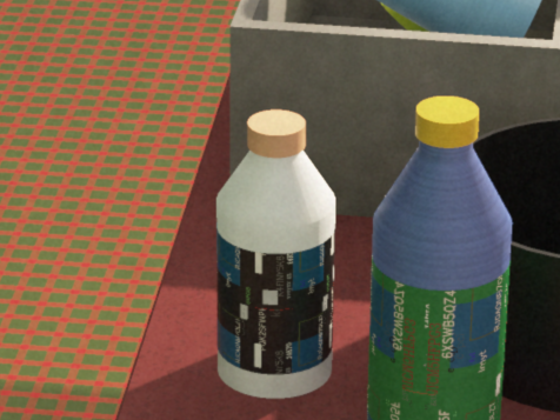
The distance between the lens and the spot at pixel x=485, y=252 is 1.2 meters.
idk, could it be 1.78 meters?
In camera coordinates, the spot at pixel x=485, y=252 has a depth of 1.2 meters.
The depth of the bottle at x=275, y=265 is 1.3 meters.
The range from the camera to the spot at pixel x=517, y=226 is 1.45 meters.
